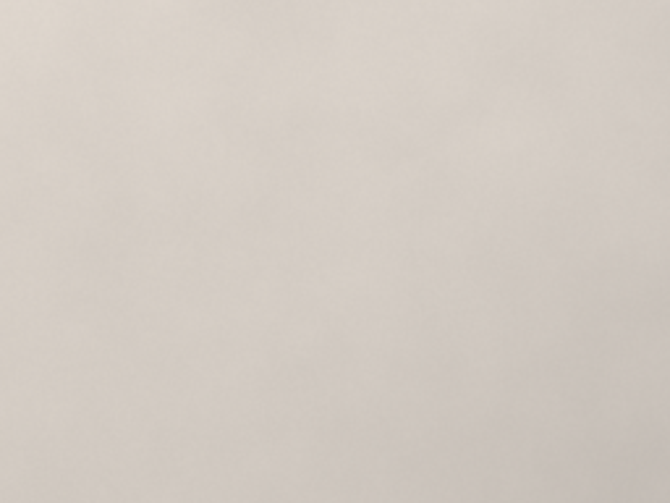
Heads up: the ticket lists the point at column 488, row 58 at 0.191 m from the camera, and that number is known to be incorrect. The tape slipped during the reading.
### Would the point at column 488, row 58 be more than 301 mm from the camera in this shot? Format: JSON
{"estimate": false}

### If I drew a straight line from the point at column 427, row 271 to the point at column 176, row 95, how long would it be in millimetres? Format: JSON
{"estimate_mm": 58}

